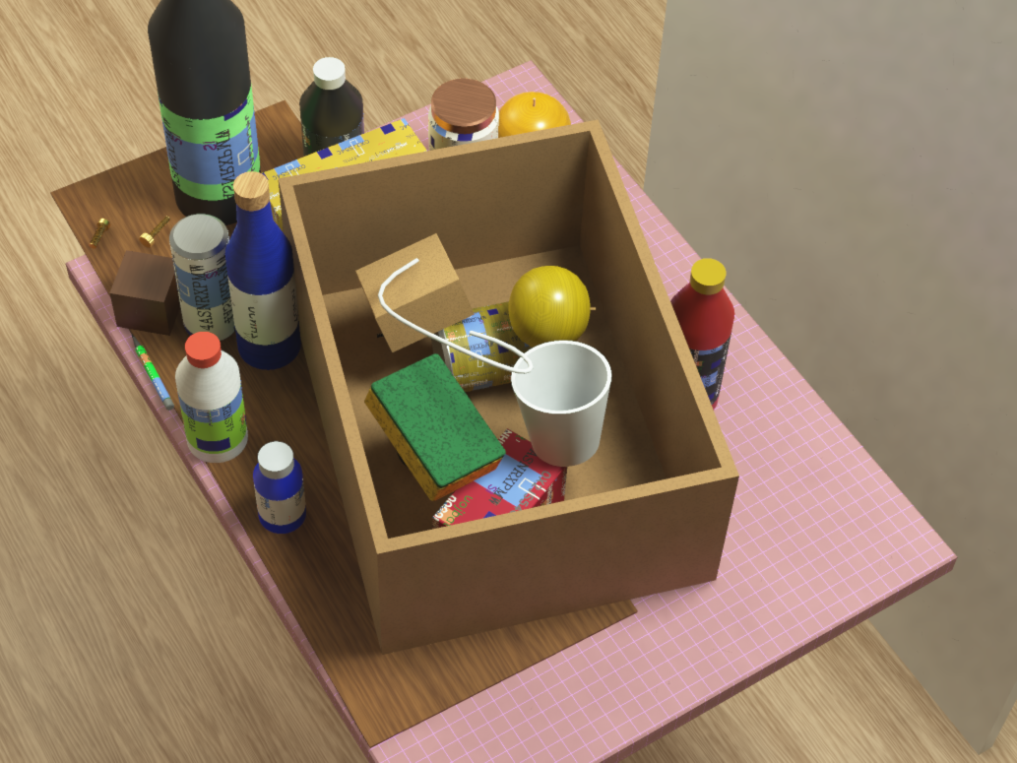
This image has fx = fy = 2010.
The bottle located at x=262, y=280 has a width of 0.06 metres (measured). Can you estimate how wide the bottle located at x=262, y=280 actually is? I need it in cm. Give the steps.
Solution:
Actual span ≈ 6.0 cm (given)
Answer: 6.0 cm
